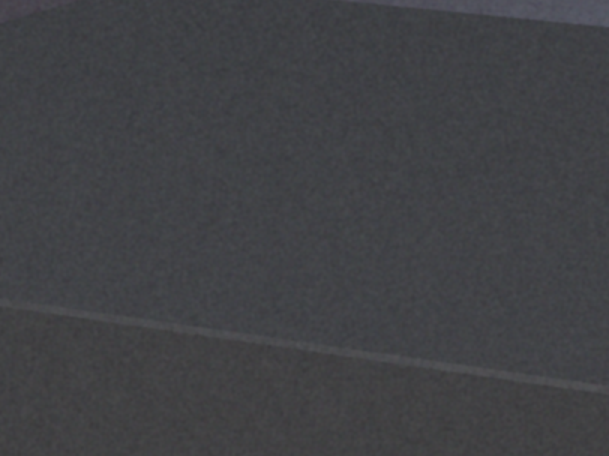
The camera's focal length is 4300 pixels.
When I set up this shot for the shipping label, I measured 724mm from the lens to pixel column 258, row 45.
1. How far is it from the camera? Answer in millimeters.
724
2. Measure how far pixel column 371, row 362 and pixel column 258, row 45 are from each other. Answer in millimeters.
201
